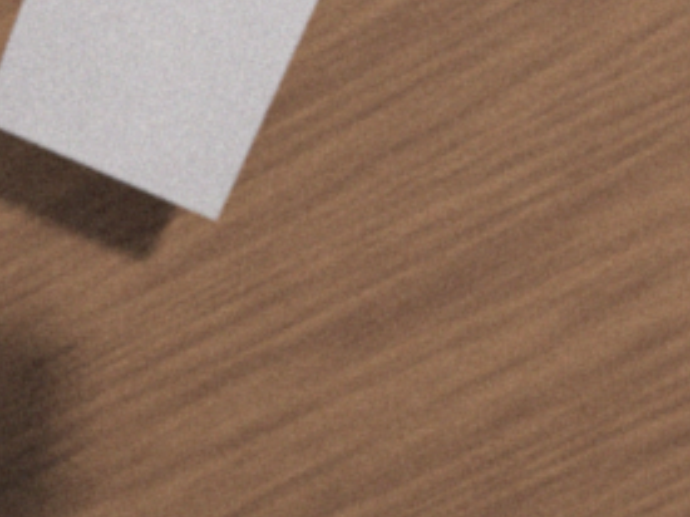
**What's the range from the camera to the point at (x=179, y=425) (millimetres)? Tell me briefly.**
The depth is 215 mm.

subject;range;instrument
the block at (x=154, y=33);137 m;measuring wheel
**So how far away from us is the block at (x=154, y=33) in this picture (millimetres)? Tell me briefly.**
About 137 mm, going by the photo. Is 137 m a typo?

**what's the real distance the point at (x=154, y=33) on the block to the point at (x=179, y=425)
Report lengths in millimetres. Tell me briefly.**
103 mm

